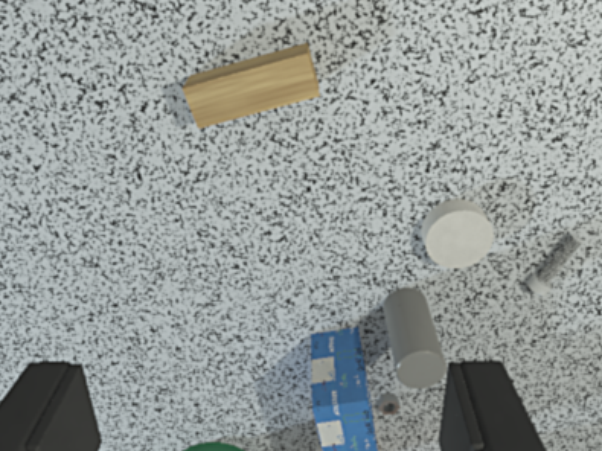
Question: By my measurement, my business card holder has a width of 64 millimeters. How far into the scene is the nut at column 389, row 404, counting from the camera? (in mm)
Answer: Approximately 584 millimeters.

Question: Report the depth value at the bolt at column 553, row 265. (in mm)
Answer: Depth: 485 millimeters.

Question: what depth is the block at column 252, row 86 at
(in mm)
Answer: The block at column 252, row 86 sits about 390 millimeters away.

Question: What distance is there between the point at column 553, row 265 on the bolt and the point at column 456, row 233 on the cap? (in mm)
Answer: roughly 96 millimeters

